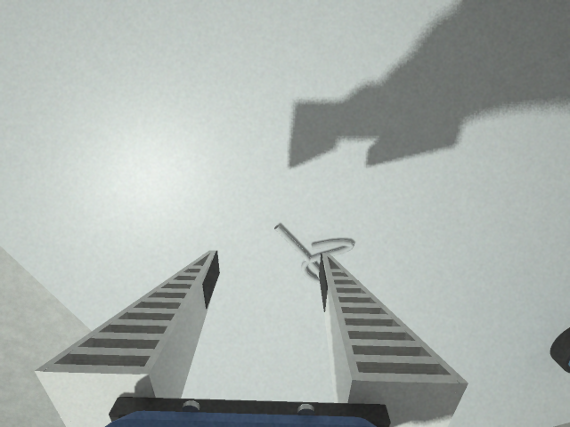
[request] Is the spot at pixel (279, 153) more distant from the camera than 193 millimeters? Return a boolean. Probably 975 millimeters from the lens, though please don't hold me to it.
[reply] true
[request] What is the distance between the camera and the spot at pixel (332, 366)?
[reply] around 118 millimeters
